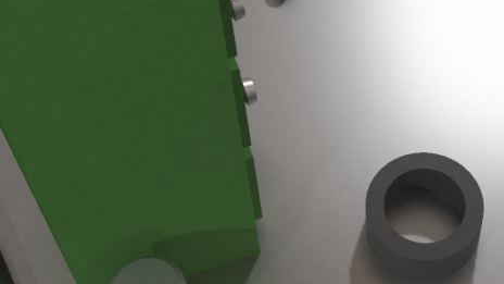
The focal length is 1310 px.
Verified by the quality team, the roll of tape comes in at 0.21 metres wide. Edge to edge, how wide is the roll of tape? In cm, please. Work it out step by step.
Physical size ≈ 21.0 cm (from the question)
There's nothing to calculate: the width is 21.0 cm.
